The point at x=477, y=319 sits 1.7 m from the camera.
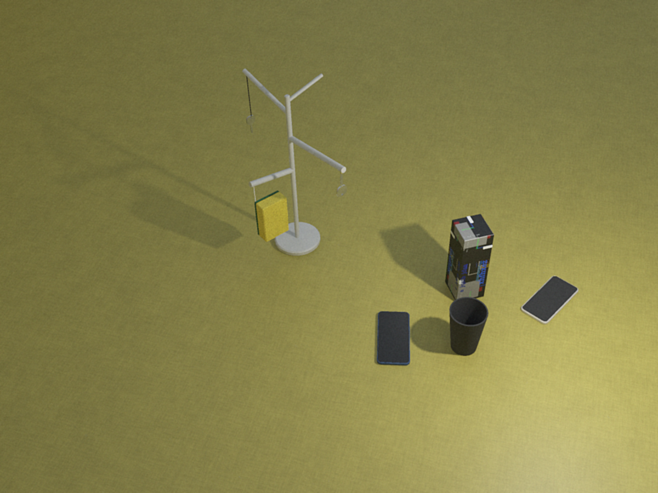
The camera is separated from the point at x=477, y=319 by 1.7 m.
